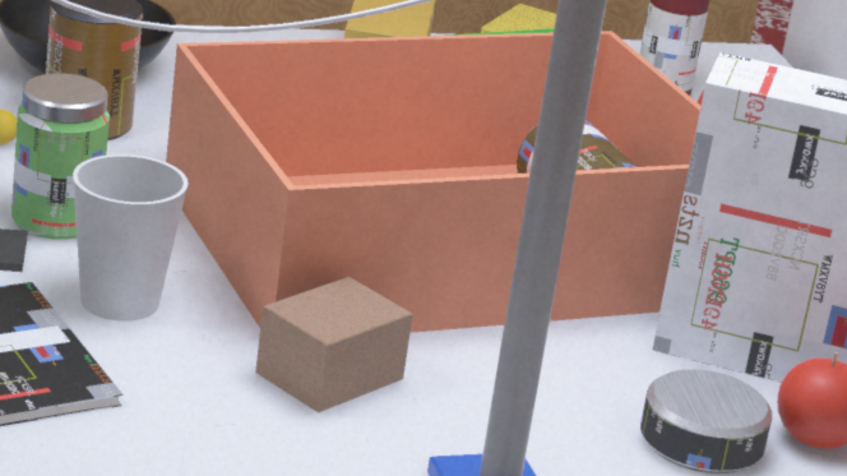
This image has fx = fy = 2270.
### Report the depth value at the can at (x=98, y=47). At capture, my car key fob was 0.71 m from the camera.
Around 1.81 m

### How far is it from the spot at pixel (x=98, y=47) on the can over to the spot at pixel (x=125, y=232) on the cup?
Around 0.3 m

